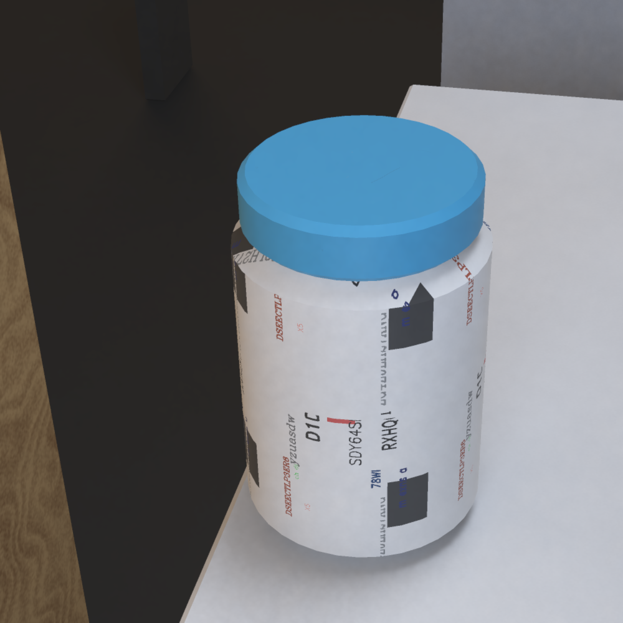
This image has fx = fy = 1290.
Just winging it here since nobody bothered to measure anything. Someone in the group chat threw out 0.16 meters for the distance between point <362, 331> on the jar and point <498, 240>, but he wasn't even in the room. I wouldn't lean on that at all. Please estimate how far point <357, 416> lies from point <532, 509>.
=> Around 0.077 meters.
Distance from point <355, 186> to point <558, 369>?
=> Around 0.141 meters.
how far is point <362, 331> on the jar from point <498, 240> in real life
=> Around 0.195 meters.
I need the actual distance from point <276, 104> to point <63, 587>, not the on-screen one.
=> Around 1.753 meters.
